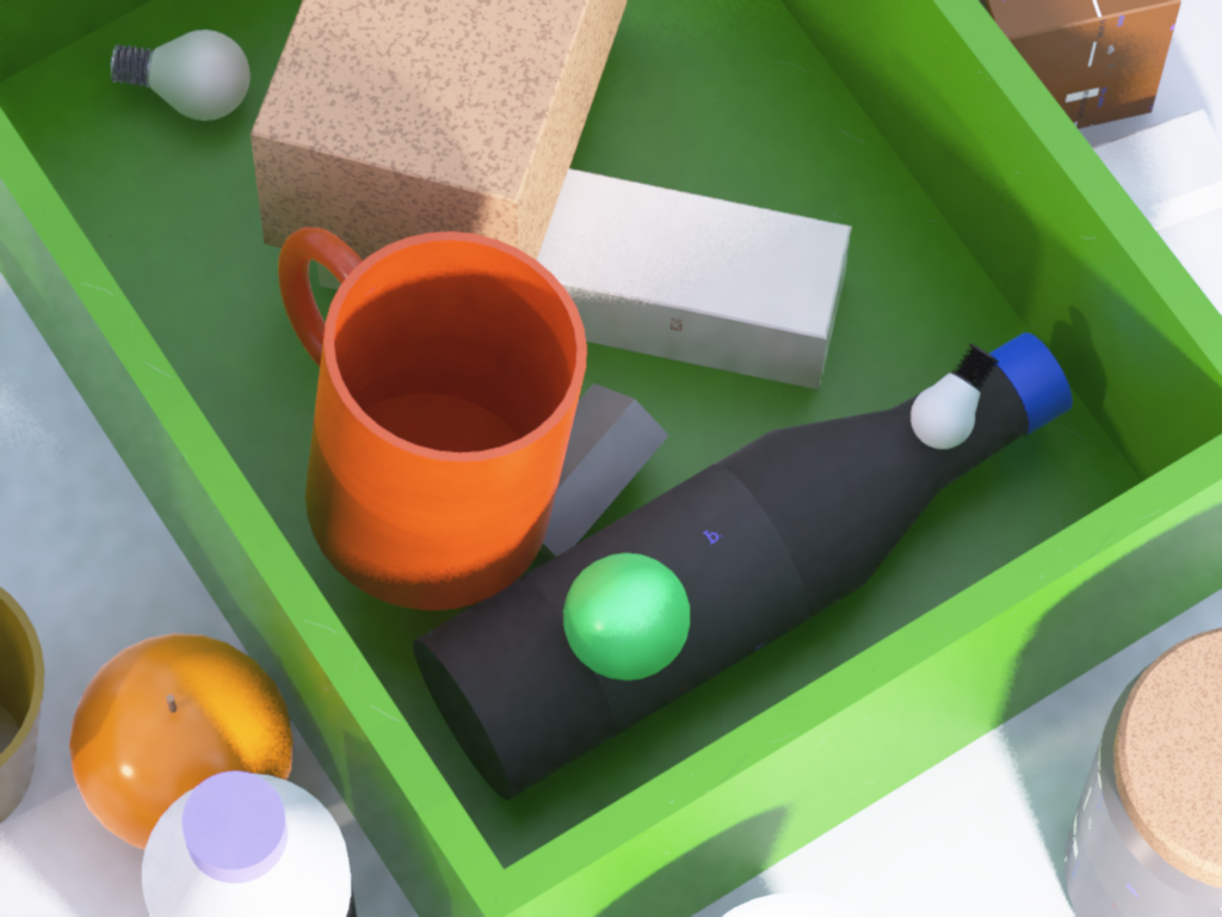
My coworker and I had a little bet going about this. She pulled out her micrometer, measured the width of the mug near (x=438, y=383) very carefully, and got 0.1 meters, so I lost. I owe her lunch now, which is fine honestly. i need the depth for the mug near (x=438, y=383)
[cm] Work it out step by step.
Real span ~ 10.0 cm (your figure)
Opposite edges: (314, 416), (570, 425)
Apparent span = sqrt((570 - 314)**2 + (425 - 416)**2) = 256 px
Focal length ~ 4180 px
Depth = focal length * real span / apparent span = 4180 * 10.0 / 256 = 163.3 cm
